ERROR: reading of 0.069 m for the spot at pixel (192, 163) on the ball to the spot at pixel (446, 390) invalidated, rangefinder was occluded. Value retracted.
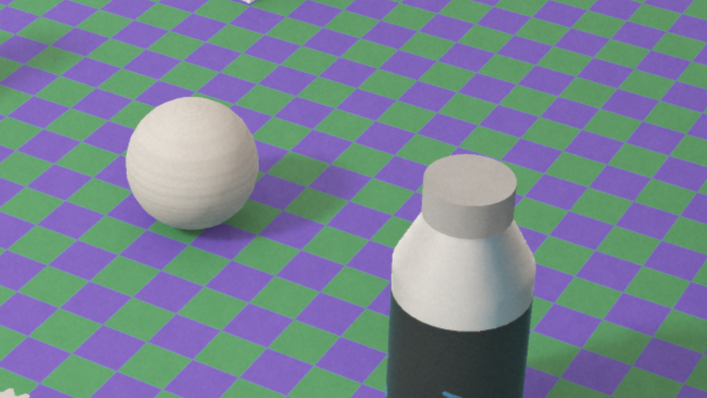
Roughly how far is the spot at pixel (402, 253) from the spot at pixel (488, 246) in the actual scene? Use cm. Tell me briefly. Around 3.1 centimeters, point to point.
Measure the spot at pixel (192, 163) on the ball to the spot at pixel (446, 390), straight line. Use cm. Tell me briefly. ~15.9 centimeters
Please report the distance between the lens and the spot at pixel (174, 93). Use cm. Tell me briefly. 88.8 centimeters from the camera.
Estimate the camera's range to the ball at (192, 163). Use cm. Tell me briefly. 76.7 centimeters or so.
